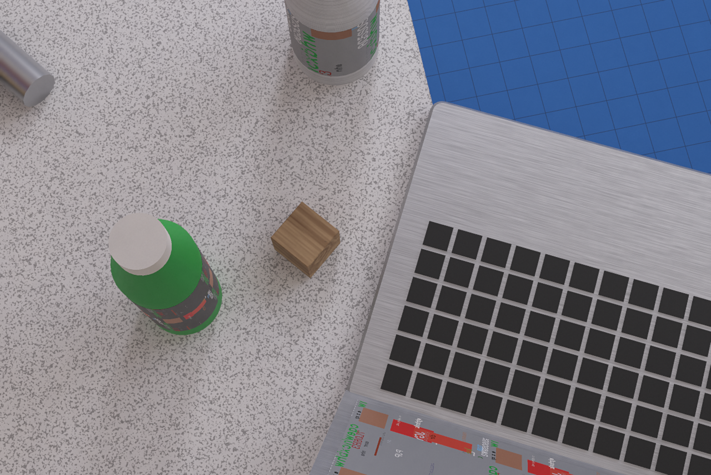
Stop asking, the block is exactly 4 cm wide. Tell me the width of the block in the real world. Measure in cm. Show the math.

Real size ~ 4.0 cm (your figure)
Answer: 4.0 cm
